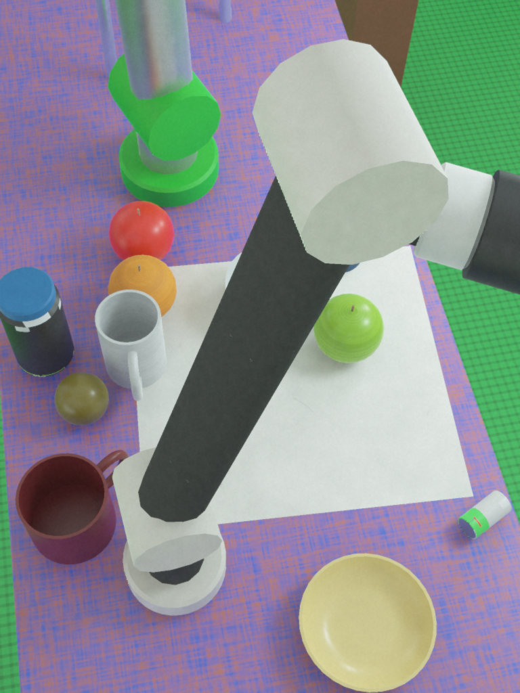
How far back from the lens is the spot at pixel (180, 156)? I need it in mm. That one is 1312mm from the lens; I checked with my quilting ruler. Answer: 1312
